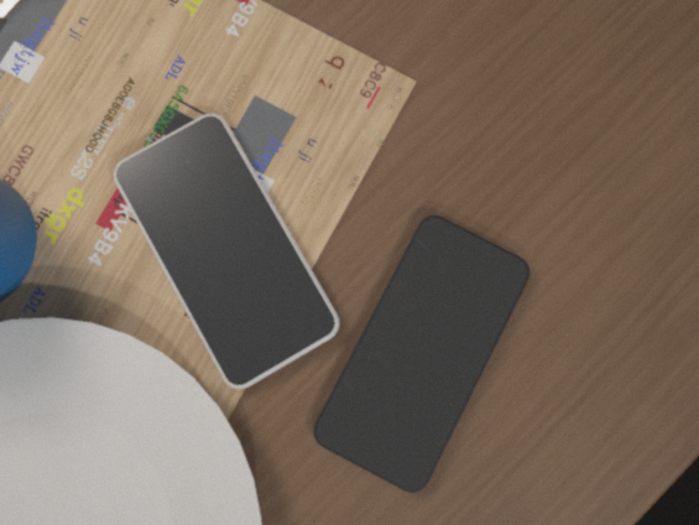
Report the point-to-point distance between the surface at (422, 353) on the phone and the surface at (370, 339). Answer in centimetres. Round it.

They're about 3 centimetres apart.

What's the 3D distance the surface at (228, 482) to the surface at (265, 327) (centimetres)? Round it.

Around 9 centimetres, point to point.

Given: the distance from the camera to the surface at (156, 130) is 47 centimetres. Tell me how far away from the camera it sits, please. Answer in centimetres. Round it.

You said it's 47 centimetres.

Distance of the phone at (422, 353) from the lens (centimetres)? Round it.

That's 44 centimetres.

